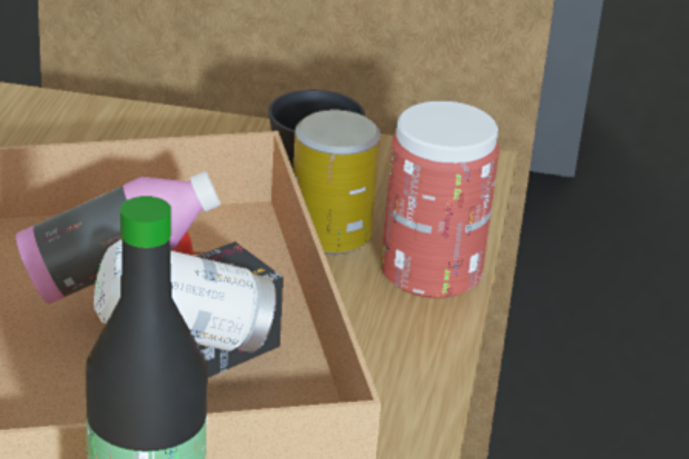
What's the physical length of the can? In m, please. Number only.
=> 0.13
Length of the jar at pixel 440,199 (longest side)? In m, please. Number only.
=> 0.16
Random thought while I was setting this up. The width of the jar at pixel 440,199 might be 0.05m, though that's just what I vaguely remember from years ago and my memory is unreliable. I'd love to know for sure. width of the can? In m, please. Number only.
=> 0.07
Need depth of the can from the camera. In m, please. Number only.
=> 1.41
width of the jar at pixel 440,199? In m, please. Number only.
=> 0.09
